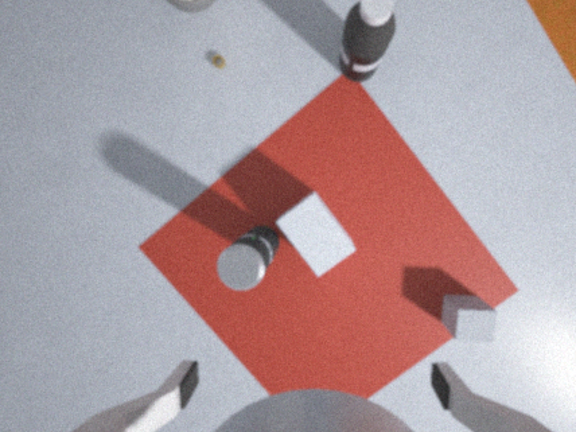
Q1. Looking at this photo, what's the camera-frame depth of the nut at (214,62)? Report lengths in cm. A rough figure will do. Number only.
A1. 45

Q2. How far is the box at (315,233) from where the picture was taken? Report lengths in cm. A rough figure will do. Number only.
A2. 41

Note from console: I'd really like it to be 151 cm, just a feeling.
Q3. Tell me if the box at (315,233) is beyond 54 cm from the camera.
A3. No

